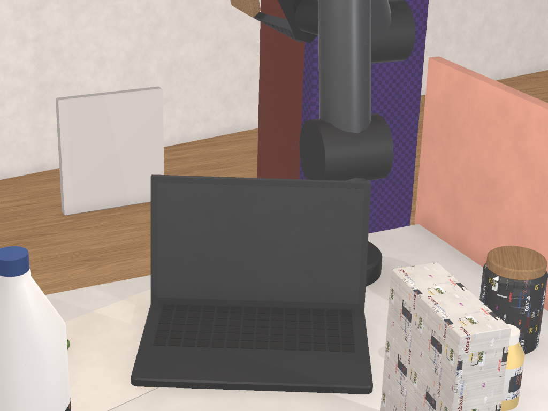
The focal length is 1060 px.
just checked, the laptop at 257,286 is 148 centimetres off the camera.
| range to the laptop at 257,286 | 148 centimetres |
